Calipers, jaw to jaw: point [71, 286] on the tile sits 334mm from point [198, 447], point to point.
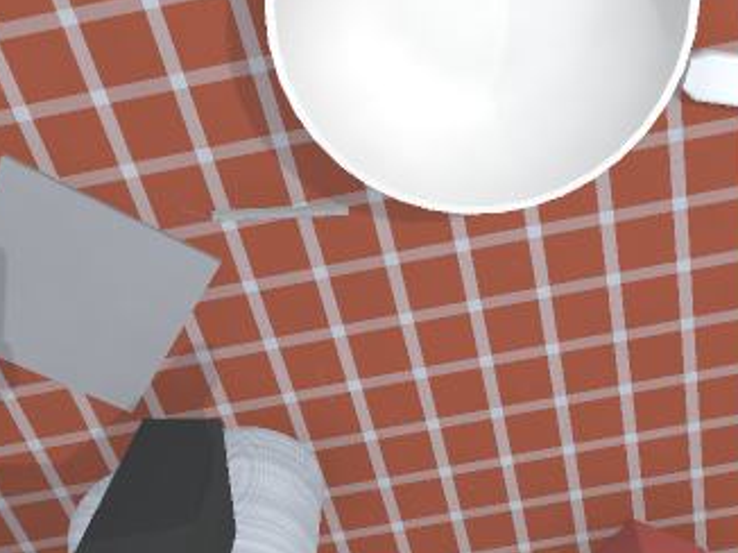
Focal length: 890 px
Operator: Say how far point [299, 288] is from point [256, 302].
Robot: 22mm
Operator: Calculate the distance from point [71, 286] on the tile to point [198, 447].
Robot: 334mm
